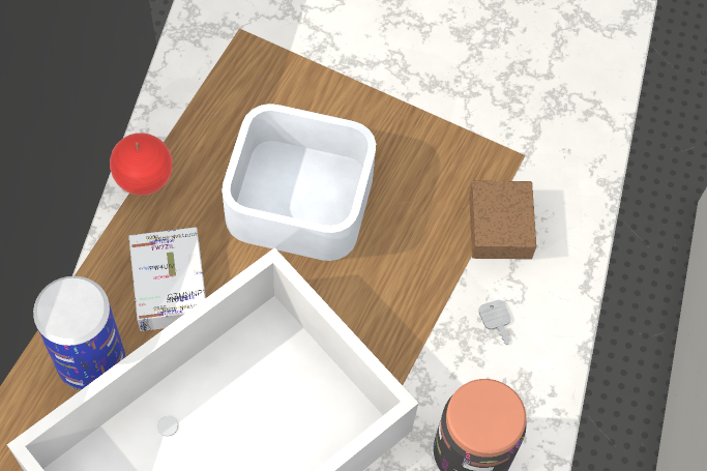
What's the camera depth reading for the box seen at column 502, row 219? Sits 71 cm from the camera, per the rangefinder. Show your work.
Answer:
Distance = 71.0 cm, as given
There's nothing to calculate: the depth is 71.0 cm.
